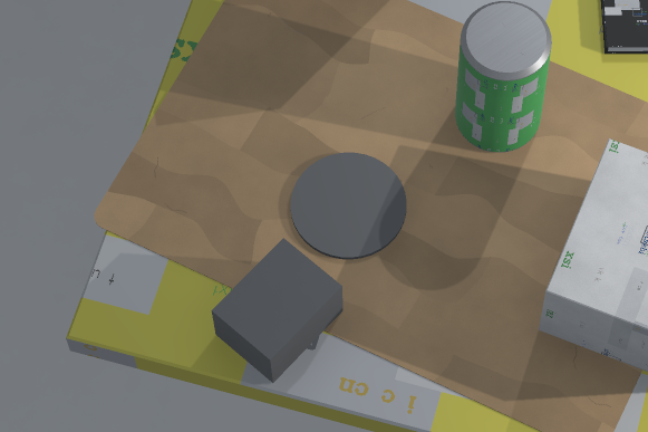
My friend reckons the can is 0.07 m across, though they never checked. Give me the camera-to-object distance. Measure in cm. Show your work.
Physical size ≈ 6.4 cm
Edges: (459, 70), (546, 83)
Apparent size = sqrt((546 - 459)^2 + (83 - 70)^2) = 88 px
Focal length ≈ 2110 px
Depth = focal length * physical size / apparent size = 2110 * 6.4 / 88 = 153.5 cm
